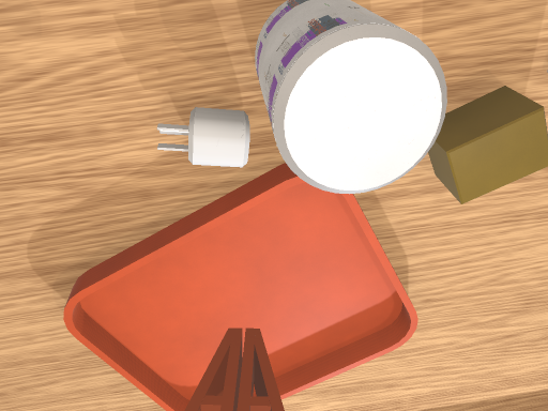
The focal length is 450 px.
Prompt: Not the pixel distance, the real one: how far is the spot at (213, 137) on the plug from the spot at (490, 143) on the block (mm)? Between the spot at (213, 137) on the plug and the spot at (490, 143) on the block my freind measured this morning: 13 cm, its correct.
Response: 130 mm

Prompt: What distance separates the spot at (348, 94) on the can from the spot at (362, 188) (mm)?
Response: ~35 mm

